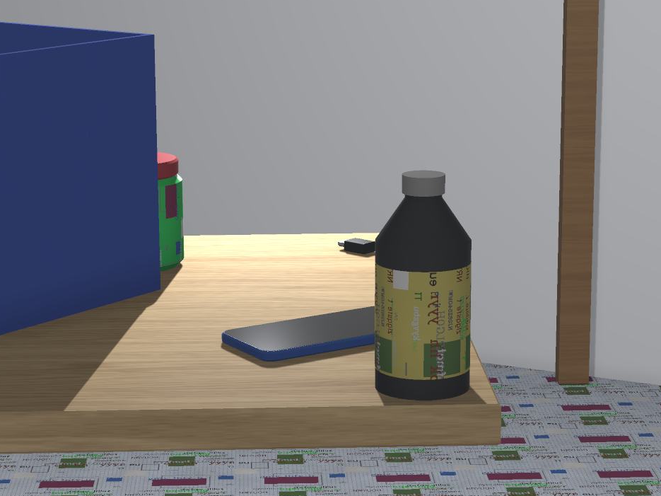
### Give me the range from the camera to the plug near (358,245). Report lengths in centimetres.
It's roughly 177 cm from the lens.

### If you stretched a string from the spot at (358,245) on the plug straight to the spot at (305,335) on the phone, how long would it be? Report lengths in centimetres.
Straight line: 32 cm.

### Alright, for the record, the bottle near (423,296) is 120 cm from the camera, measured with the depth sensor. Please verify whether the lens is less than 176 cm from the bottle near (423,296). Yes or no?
Yes

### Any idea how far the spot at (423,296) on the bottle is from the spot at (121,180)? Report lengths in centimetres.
Straight line: 35 cm.

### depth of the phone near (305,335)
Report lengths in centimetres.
That's 134 cm.

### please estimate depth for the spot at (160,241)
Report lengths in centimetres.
156 cm.

